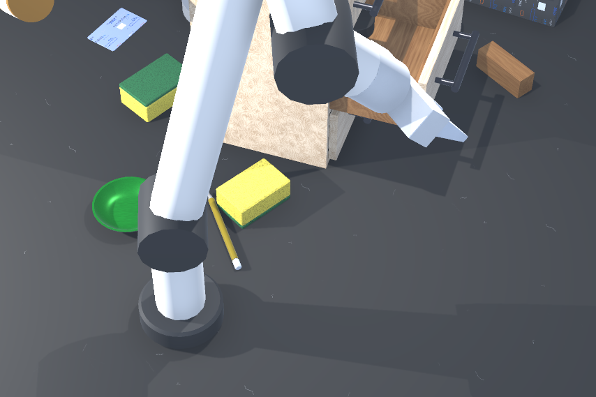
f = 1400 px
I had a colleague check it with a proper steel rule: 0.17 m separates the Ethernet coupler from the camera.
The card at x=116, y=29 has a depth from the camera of 2.2 m.
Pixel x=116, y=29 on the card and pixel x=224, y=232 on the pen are 0.5 m apart.
